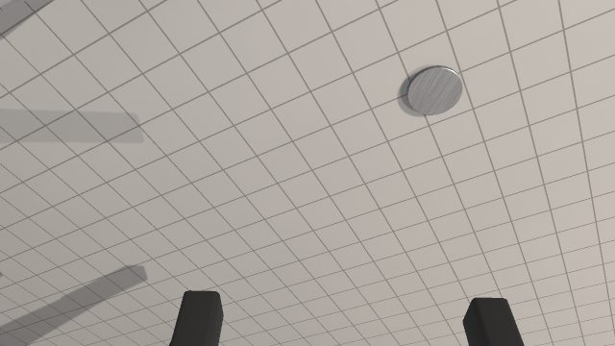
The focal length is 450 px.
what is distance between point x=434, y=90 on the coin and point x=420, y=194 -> As the crow flies, point x=434, y=90 on the coin to point x=420, y=194 is 2.1 inches.
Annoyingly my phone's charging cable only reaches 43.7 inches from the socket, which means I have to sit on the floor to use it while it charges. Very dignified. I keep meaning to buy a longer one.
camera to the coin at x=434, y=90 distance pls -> The camera sees the coin at x=434, y=90 at a depth of 6.3 inches.
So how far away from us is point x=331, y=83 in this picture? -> The camera is separated from point x=331, y=83 by 6.4 inches.
